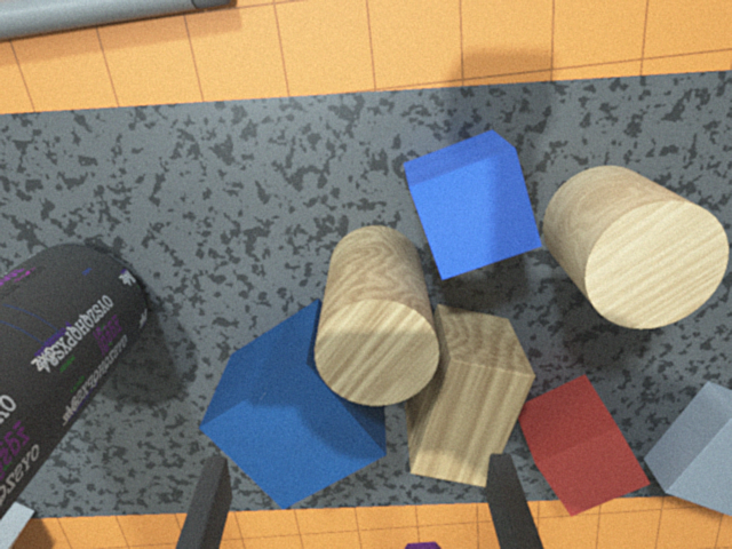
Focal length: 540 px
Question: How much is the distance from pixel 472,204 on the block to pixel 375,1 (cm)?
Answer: 7.6

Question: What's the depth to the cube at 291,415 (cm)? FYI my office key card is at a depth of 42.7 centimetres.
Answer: 19.2

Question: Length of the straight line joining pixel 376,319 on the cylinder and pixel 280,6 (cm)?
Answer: 11.2

